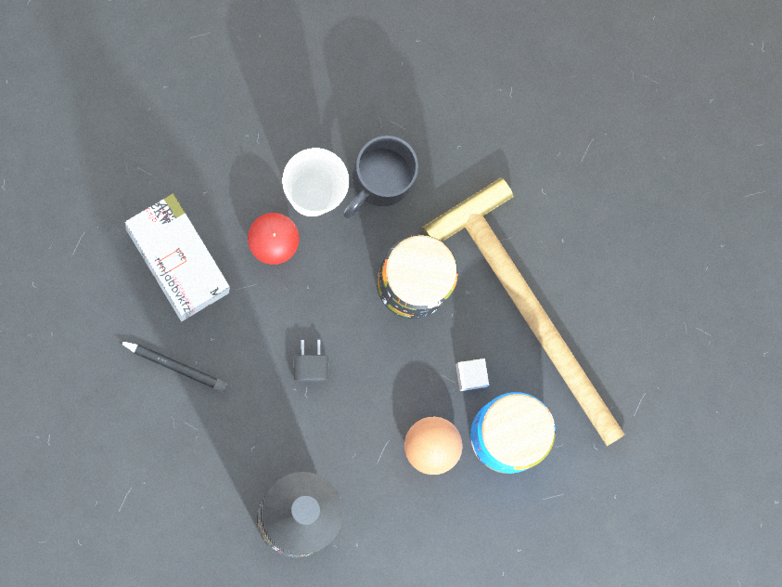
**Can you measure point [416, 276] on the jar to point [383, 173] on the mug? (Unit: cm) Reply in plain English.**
Estimated: 19 cm.

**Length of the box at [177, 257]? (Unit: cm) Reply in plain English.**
It's about 13 cm long.

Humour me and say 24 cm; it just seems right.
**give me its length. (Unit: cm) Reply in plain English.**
Around 13 cm, longest side.

